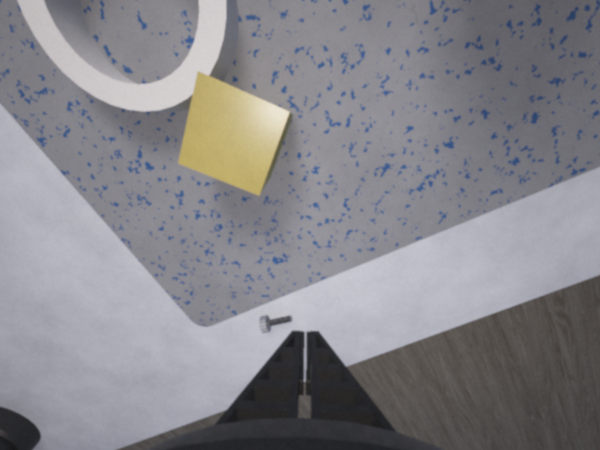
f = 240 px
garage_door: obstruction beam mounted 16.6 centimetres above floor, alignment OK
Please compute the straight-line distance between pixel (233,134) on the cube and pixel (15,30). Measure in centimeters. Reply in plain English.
Measured point to point, pixel (233,134) on the cube and pixel (15,30) are 15.2 centimetres apart.
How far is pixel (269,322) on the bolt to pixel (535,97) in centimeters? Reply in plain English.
Between pixel (269,322) on the bolt and pixel (535,97), the distance is 24.6 centimetres.
